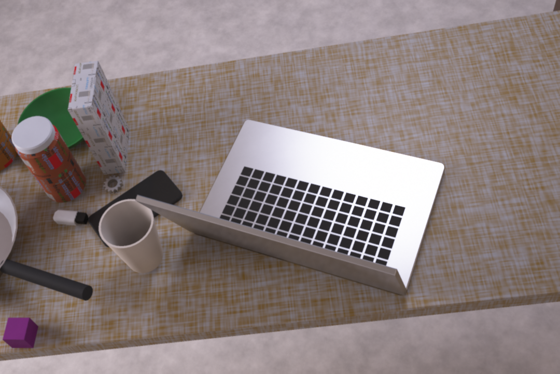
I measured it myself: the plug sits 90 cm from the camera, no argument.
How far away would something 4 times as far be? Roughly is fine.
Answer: 360 cm
